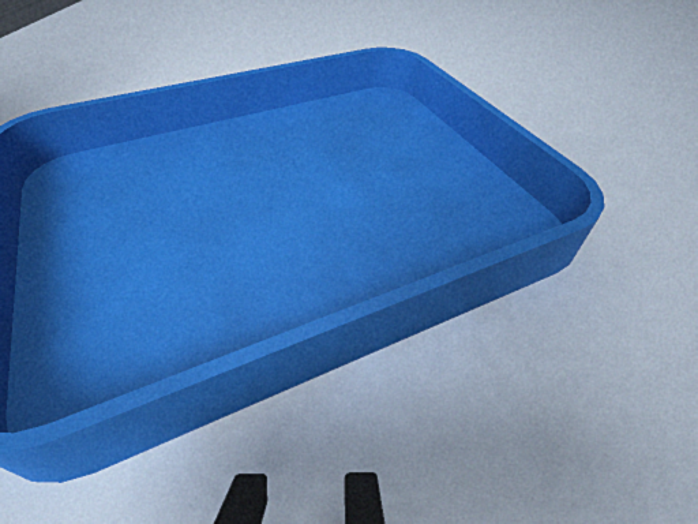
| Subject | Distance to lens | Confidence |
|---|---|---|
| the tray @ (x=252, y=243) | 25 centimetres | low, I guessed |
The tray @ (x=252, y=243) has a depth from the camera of 20 centimetres.
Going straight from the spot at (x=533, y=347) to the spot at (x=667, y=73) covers 32 centimetres.
